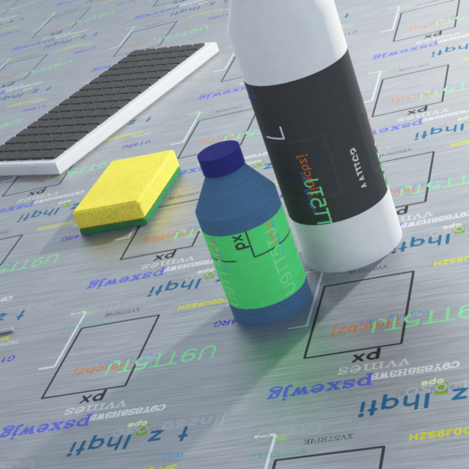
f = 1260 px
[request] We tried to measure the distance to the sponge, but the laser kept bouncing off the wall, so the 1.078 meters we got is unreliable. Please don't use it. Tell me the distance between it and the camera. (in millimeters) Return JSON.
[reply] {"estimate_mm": 1113}
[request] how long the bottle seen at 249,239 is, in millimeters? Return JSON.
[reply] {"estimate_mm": 131}
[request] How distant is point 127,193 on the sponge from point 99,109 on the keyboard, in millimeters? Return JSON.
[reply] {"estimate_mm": 290}
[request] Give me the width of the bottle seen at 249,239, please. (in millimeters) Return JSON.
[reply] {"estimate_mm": 58}
